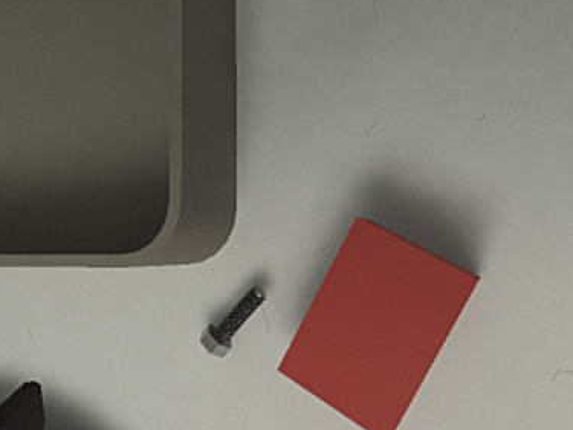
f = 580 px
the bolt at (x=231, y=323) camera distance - 18 centimeters
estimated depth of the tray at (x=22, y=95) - 22 centimeters
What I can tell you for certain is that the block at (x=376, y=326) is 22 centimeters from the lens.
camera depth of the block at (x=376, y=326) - 22 centimeters
